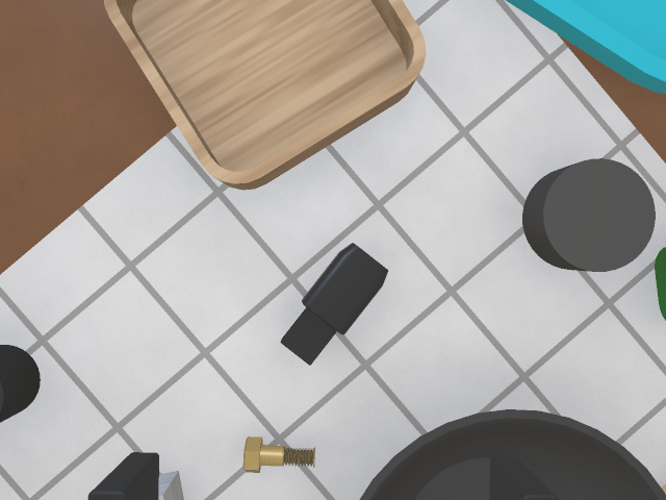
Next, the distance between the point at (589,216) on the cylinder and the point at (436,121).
0.071m

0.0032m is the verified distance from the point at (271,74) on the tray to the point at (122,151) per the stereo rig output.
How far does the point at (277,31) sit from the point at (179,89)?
0.046m

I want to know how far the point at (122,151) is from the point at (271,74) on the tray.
About 0.069m, going by the photo. Is 0.0032m a typo?

